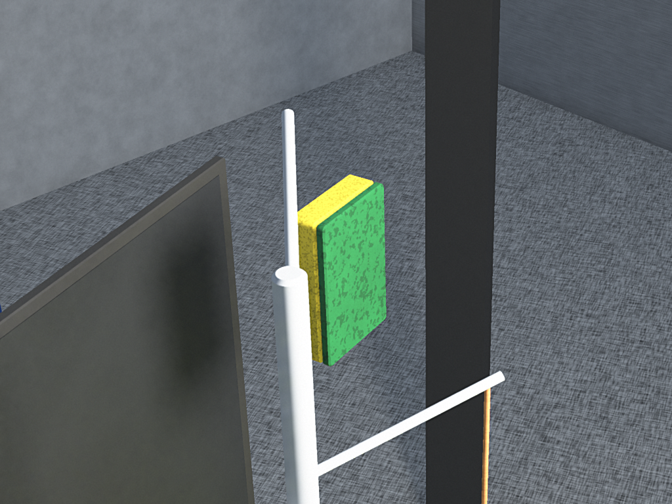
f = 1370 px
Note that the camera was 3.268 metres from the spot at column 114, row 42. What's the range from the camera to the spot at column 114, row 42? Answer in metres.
Depth: 3.268 metres.
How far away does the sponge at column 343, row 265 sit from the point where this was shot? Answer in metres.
The camera is 0.703 metres from the sponge at column 343, row 265.
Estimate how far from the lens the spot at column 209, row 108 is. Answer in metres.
That's 3.542 metres.
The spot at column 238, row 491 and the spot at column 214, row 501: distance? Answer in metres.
It comes to 0.03 metres.
